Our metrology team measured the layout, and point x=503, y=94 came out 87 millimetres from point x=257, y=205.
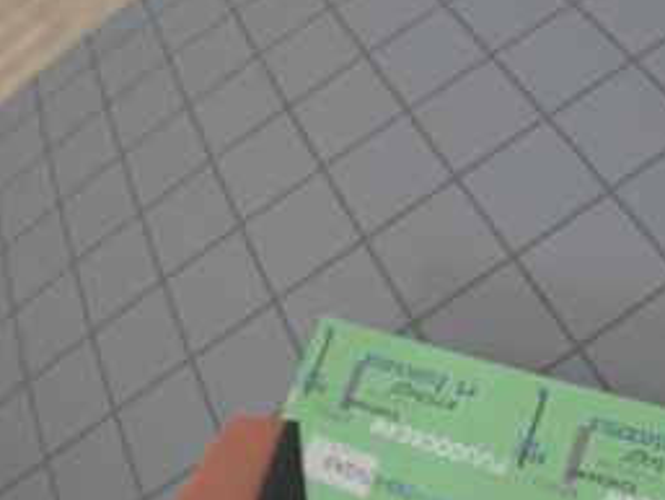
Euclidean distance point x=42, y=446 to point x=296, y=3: 188 millimetres
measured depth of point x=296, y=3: 301 millimetres
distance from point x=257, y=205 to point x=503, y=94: 87 millimetres
